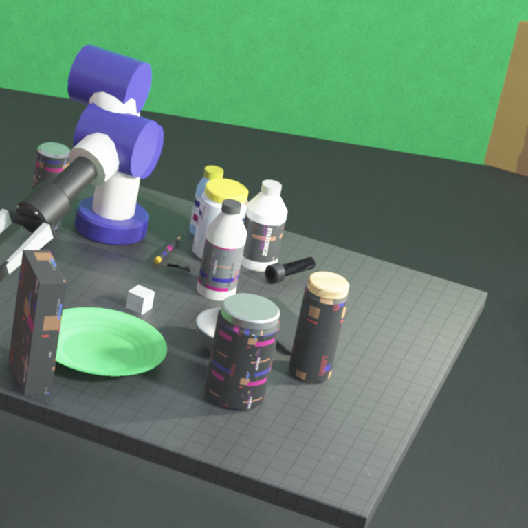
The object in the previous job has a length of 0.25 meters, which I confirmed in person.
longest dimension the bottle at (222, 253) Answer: 0.16 meters.
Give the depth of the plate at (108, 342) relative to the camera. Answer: 2.64 meters.
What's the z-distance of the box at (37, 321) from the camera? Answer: 2.44 meters.
